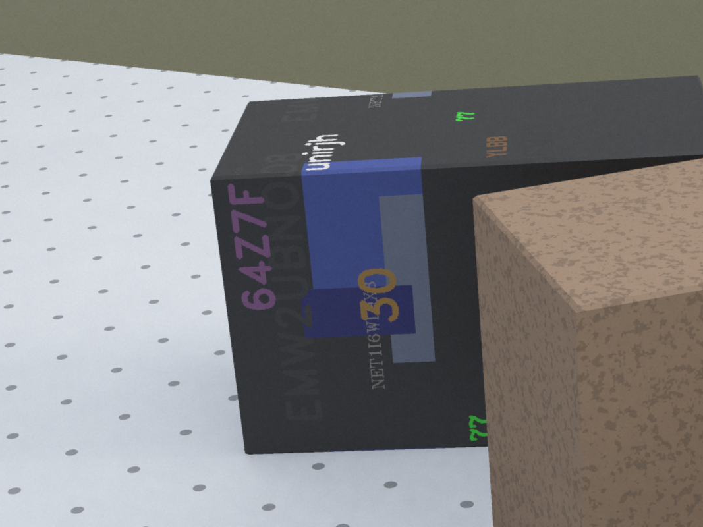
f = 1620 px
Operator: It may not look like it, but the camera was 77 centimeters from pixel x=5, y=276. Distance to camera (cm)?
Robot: 77
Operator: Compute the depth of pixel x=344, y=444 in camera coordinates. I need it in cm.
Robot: 58.3
